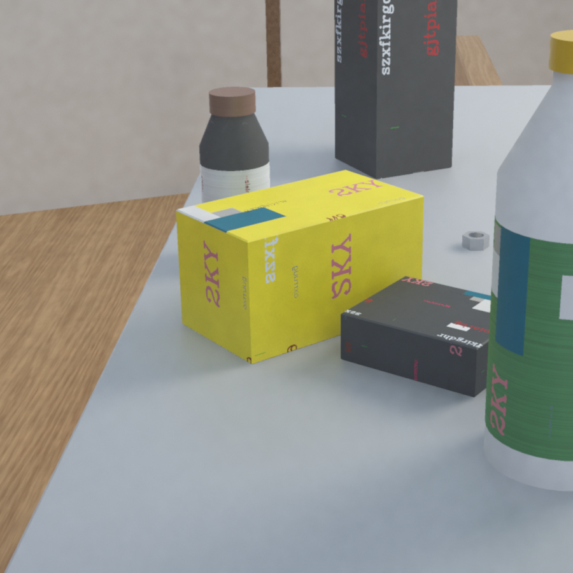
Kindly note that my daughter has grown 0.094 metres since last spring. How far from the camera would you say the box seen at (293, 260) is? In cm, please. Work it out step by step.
Real size ≈ 14.5 cm
Edge pixels: (180, 294), (422, 238)
Size in pixels = √((422 - 180)² + (294 - 238)²) = 248 px
Focal length ≈ 1170 px
Depth = focal length · real size / size in pixels = 1170 · 14.5 / 248 = 68.4 cm
